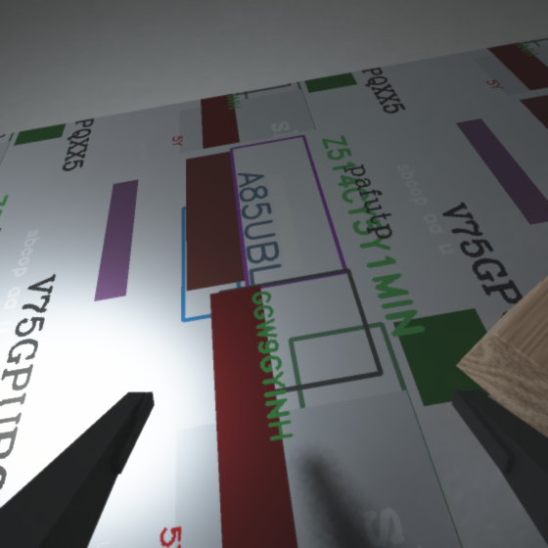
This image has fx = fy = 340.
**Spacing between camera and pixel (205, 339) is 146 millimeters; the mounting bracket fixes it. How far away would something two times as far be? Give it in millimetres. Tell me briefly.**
Going by the figure you gave, it's 292 millimeters.

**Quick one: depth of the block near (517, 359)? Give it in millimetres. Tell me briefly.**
101 millimeters from the camera.

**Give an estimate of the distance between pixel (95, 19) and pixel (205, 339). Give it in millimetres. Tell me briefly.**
1973 millimeters

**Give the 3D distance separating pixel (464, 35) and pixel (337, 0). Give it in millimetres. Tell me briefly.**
Straight line: 552 millimeters.

